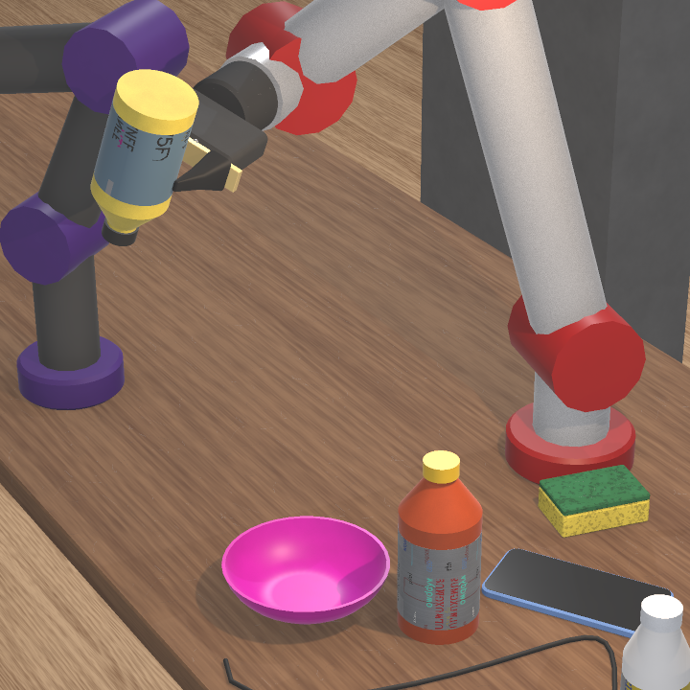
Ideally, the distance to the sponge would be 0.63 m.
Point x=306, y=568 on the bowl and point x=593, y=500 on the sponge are 0.27 m apart.
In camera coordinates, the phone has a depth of 1.74 m.
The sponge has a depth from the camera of 1.83 m.
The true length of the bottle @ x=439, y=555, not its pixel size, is 0.17 m.
